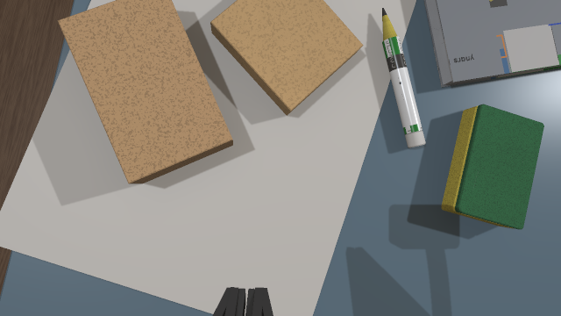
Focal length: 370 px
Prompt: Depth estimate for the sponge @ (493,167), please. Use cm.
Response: 34.2

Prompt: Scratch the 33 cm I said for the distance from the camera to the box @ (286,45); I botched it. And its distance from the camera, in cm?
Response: 32.7

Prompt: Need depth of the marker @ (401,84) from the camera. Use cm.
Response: 34.9

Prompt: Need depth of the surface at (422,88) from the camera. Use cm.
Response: 37

